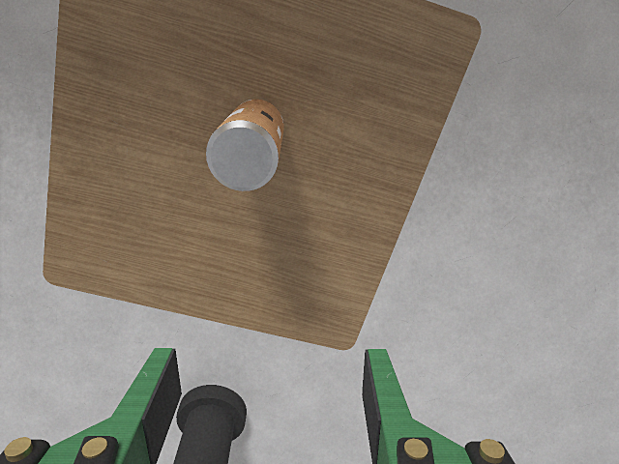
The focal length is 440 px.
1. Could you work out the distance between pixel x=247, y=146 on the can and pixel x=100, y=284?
12 inches
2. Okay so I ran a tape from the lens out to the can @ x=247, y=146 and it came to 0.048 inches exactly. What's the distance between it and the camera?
That 0.048 inches doesn't fit this picture. I'd estimate 12.4 inches.
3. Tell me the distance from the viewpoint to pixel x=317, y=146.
17.8 inches
